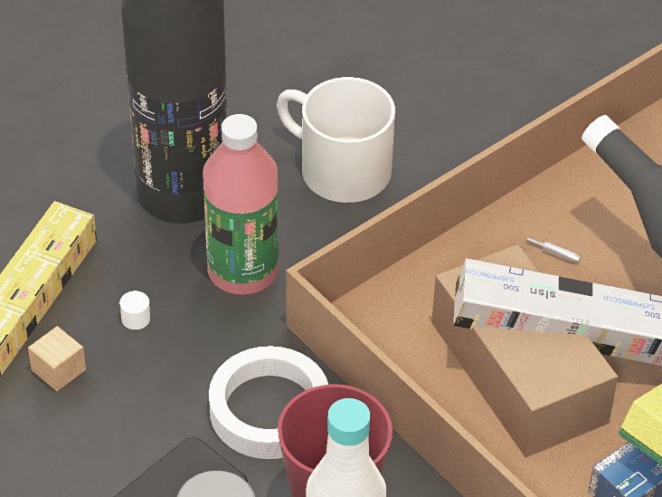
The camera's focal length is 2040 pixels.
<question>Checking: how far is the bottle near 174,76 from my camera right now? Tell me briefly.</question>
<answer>1.75 m.</answer>
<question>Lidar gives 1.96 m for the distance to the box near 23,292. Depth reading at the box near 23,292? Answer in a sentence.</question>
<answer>You said it's 1.96 m.</answer>
